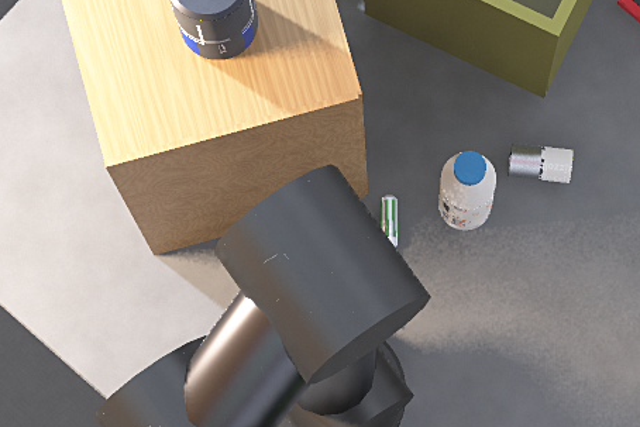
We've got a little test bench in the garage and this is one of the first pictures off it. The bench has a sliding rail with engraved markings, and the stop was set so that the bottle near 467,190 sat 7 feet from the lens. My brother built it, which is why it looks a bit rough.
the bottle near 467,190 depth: 7 feet
